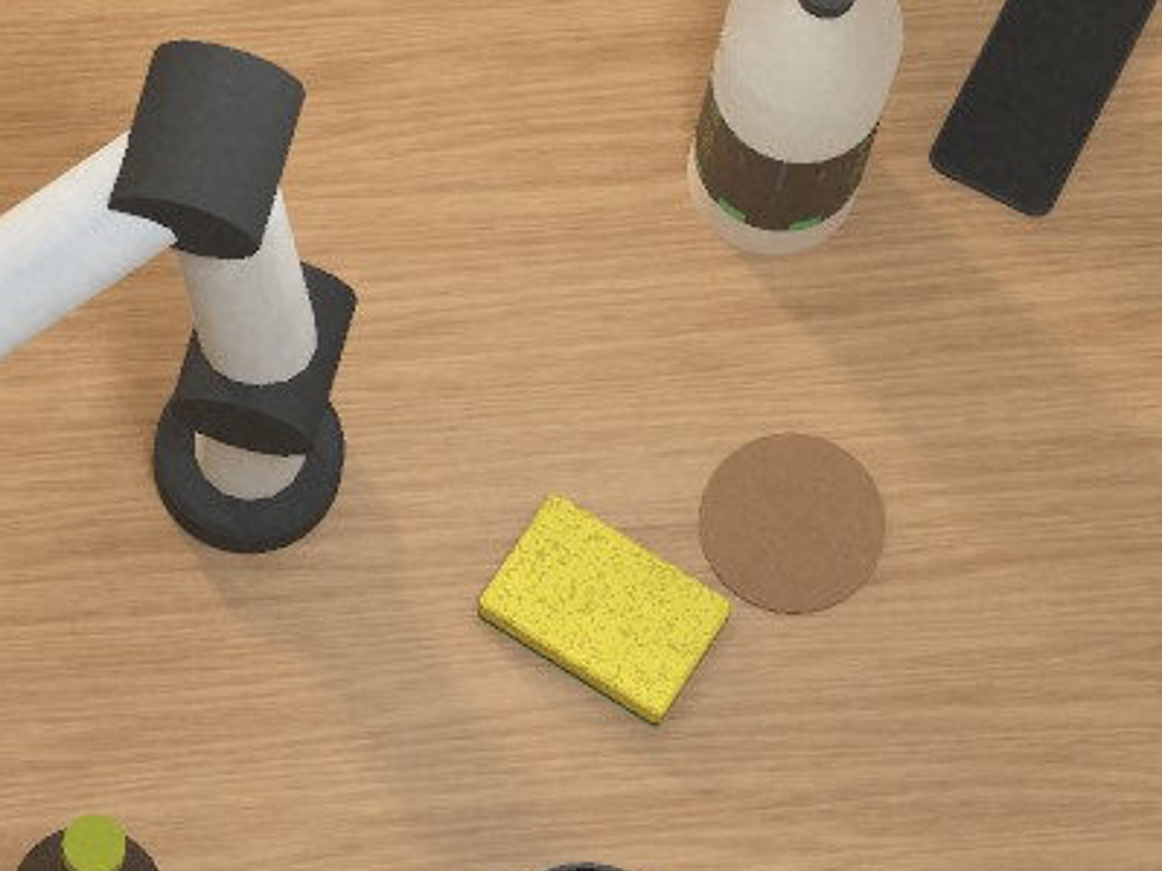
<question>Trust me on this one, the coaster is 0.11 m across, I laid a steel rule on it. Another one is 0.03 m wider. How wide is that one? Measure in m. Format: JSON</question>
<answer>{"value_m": 0.14}</answer>
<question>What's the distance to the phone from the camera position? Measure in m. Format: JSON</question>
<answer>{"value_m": 6.53}</answer>
